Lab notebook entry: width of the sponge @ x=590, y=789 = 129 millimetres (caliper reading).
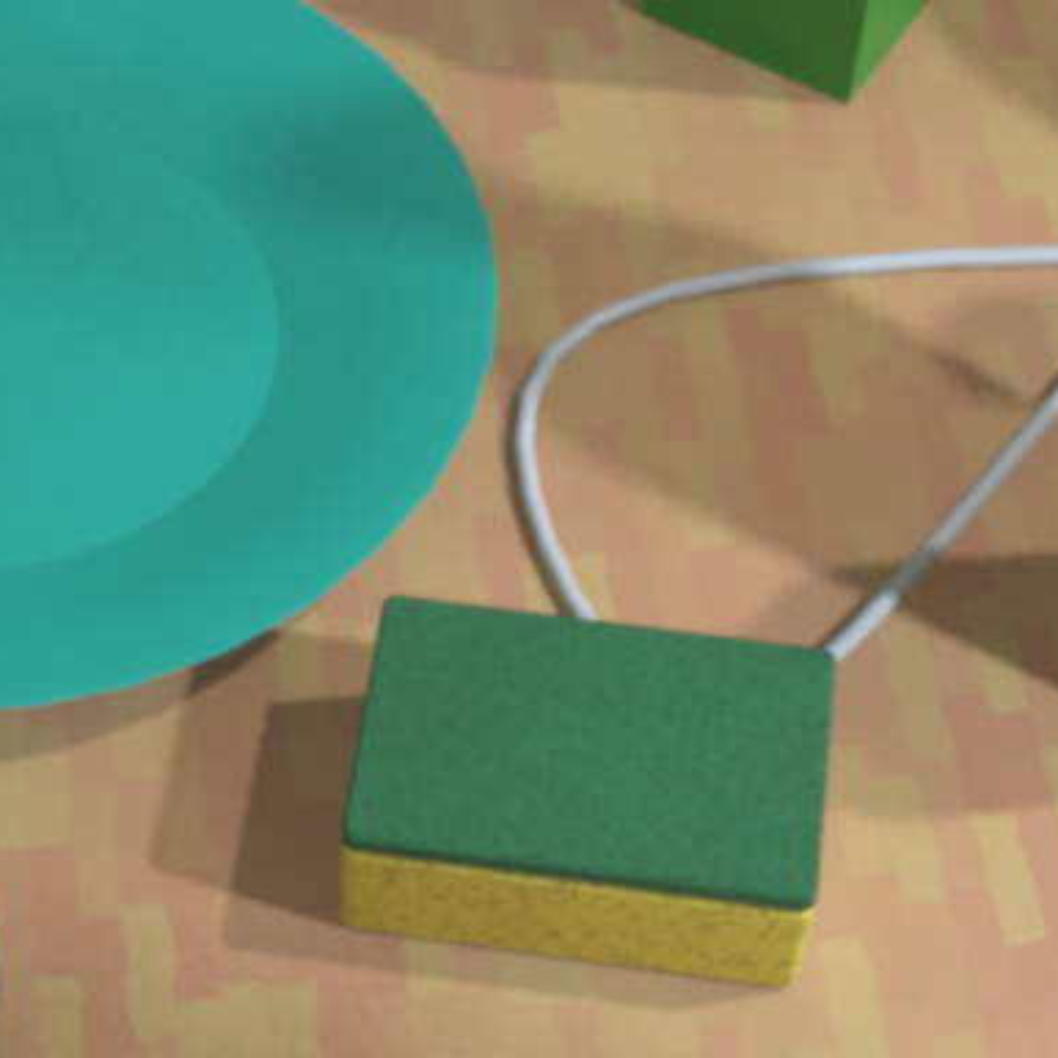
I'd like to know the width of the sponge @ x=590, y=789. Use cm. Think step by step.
Real size = 12.9 cm, as given
There's nothing to calculate: the width is 12.9 cm.
